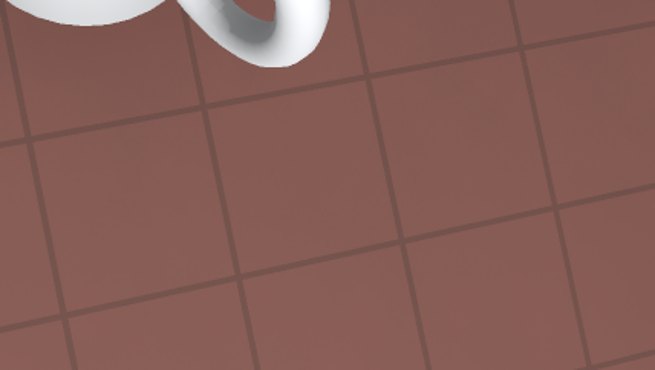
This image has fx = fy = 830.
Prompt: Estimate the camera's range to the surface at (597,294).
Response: Approximately 24.9 cm.

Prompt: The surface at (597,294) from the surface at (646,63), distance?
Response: About 7 cm apart.

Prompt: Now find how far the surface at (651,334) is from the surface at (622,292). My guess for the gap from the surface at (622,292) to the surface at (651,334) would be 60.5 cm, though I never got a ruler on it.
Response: I get 1.5 cm.

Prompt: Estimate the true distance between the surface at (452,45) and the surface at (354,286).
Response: They're about 7.5 cm apart.

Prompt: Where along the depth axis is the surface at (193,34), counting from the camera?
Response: Looks like 22.3 cm.

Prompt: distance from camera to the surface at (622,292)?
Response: Looks like 25.1 cm.

